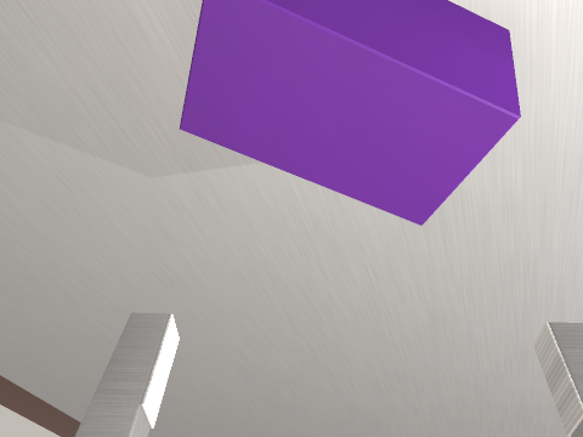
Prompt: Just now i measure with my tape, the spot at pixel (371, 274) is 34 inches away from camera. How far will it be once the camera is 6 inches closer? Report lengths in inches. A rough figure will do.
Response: 28 inches

